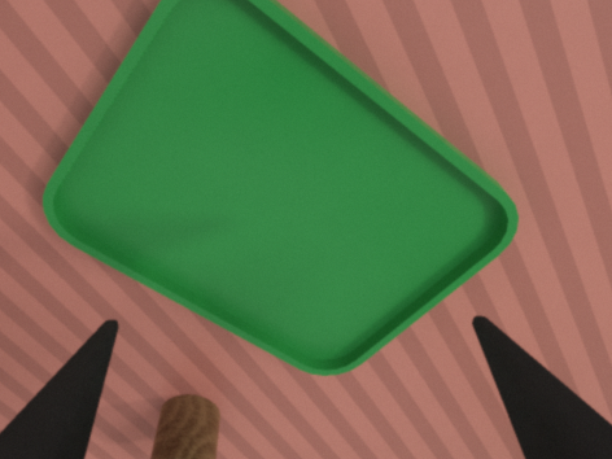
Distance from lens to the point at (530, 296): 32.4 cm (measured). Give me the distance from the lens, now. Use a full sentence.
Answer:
In camera coordinates, the point at (530, 296) has a depth of 32.4 cm.
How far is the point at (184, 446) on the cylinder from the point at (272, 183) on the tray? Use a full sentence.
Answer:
The segment joining the point at (184, 446) on the cylinder and the point at (272, 183) on the tray has a length of 18 cm.
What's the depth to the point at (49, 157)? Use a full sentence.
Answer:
The camera is separated from the point at (49, 157) by 25.6 cm.
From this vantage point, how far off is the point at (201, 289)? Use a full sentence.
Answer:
The depth at the point at (201, 289) is 30.4 cm.
